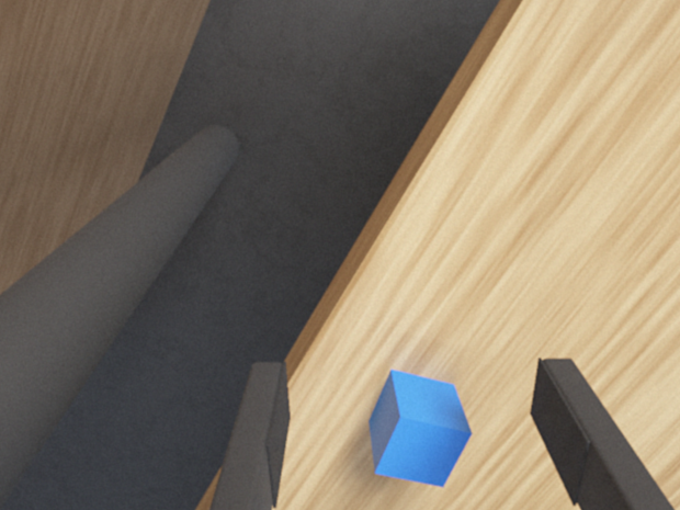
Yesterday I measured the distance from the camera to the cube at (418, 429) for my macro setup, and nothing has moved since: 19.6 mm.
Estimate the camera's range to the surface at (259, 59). 98.2 cm.
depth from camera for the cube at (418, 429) I think there's been a mix-up: it looks like 19.6 cm, not 19.6 mm.
